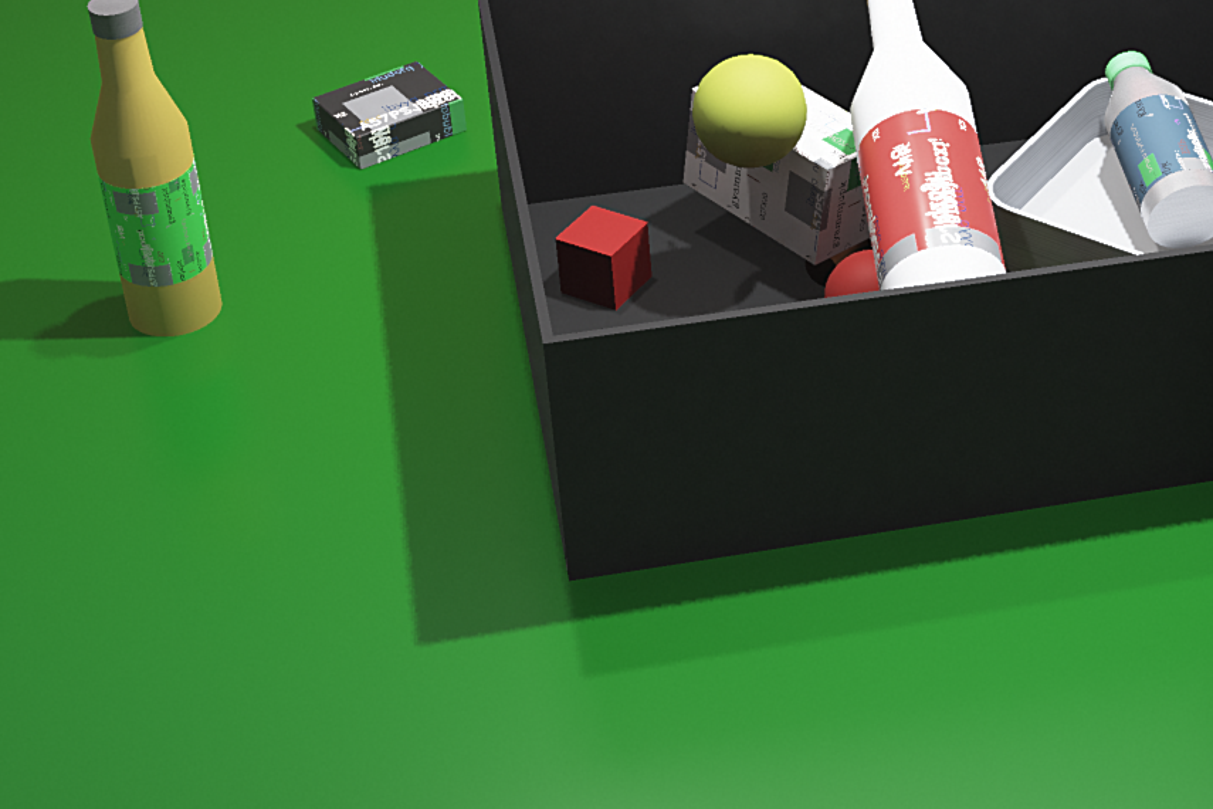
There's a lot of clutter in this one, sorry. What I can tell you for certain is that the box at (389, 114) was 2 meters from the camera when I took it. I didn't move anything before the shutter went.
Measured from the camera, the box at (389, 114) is 2 meters away.
